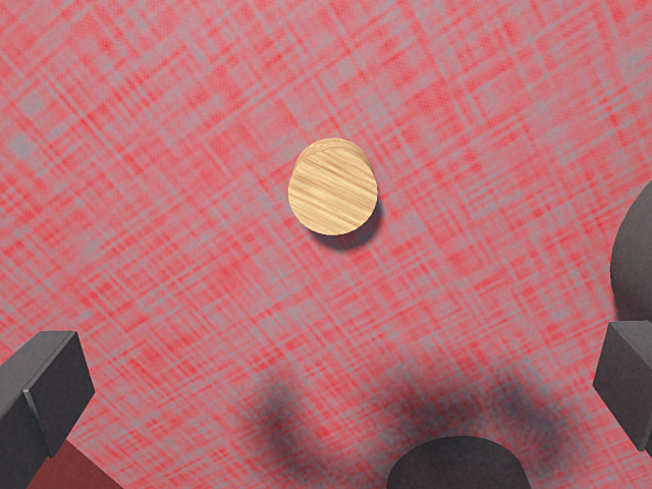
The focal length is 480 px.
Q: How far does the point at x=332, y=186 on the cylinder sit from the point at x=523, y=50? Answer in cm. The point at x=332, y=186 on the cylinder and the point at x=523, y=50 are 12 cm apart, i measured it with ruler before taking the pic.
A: 12
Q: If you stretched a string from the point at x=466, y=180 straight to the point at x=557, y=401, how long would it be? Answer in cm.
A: 18.2
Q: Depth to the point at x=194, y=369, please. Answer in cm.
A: 33.8
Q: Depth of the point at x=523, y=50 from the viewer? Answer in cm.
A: 24.7
